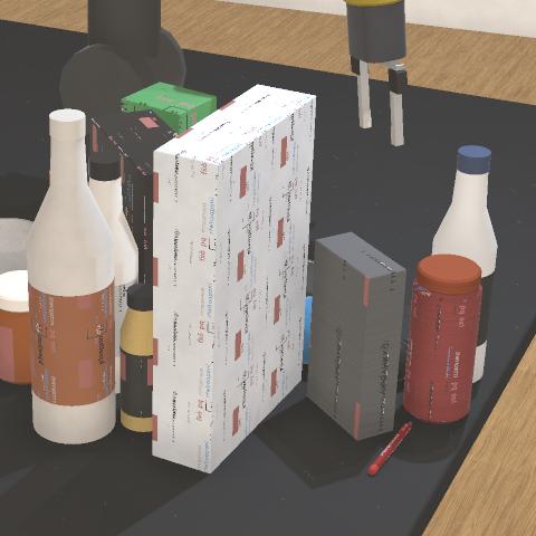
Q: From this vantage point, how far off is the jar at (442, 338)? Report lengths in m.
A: 1.38
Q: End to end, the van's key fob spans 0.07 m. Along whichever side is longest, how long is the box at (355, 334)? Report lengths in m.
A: 0.18
